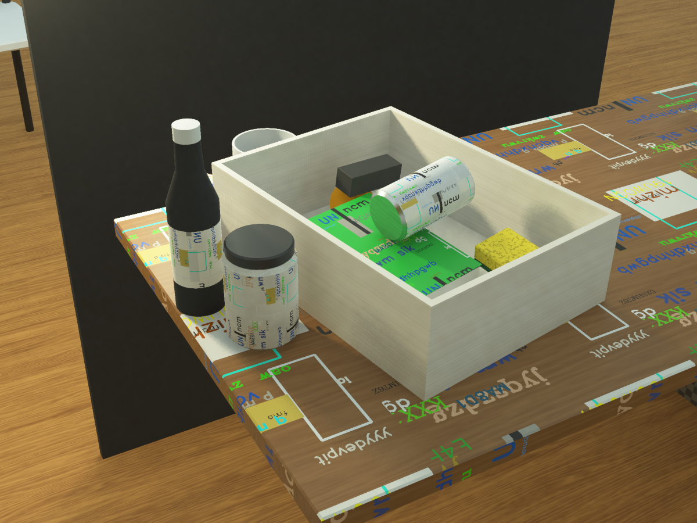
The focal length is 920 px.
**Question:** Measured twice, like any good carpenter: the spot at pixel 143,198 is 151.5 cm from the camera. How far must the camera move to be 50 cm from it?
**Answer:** 101.5 cm.

